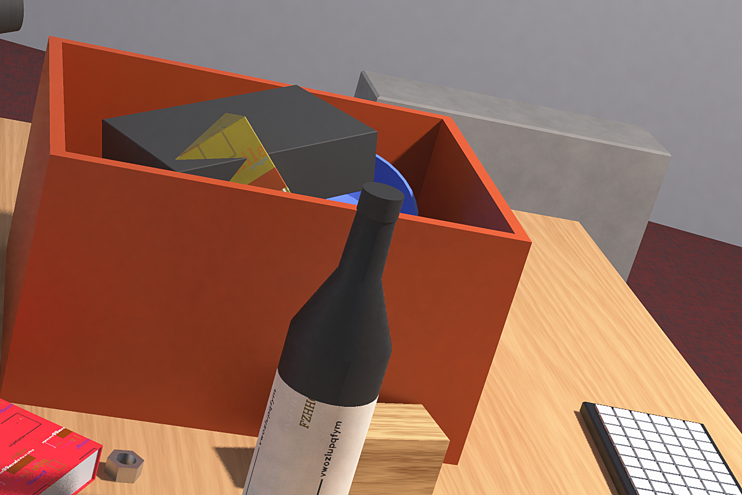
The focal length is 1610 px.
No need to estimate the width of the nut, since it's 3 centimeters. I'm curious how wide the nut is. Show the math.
True size = 3.0 cm (given)
So the width is 3.0 cm.
